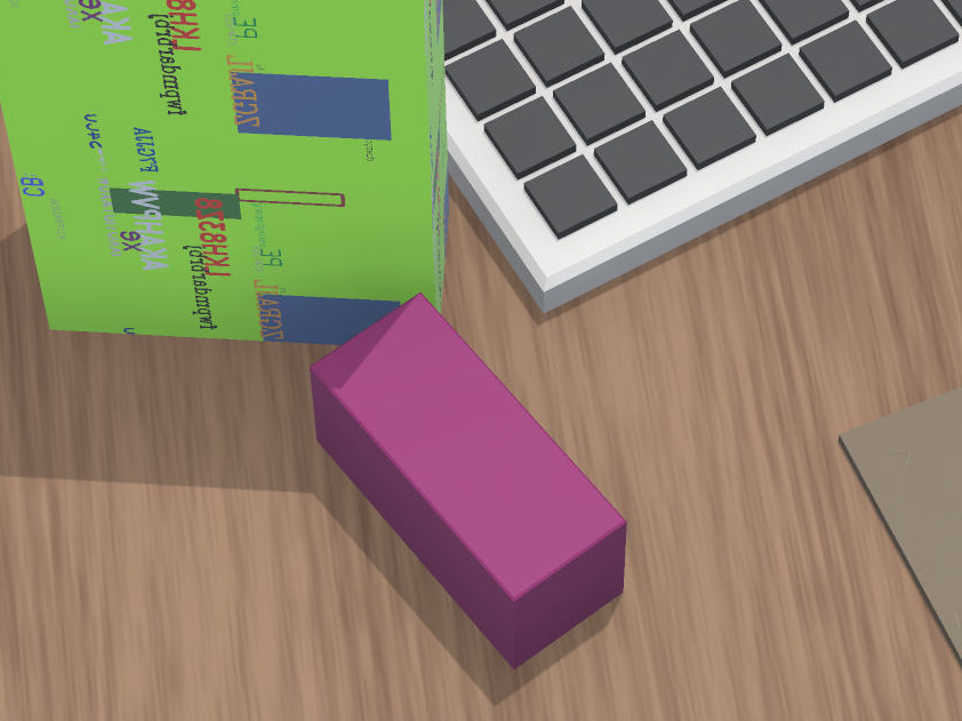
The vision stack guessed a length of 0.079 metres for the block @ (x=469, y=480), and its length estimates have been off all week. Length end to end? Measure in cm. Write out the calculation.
Depth ≈ 84.2 cm
Edge pixels: (349, 339), (588, 616)
Size in pixels = sqrt((588 - 349)^2 + (616 - 339)^2) = 366 px
Focal length ≈ 3770 px
Real size = depth * size in pixels / focal length = 84.2 * 366 / 3770 = 8.2 cm
